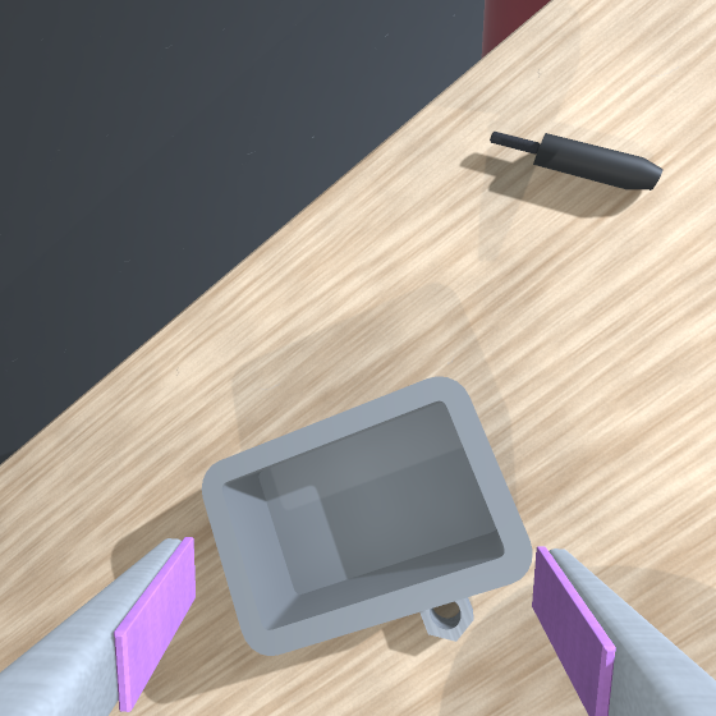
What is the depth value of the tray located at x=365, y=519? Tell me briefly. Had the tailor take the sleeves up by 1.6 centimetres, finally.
About 16.4 centimetres from the camera.
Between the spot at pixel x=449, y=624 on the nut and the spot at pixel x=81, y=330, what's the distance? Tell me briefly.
Roughly 112.3 centimetres.
